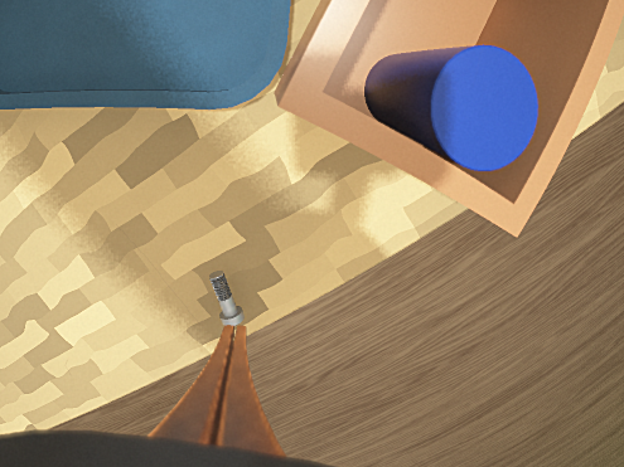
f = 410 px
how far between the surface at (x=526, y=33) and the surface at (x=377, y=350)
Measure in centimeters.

131.7 cm.

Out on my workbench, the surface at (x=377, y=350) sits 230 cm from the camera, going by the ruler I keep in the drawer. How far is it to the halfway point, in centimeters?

115 cm.

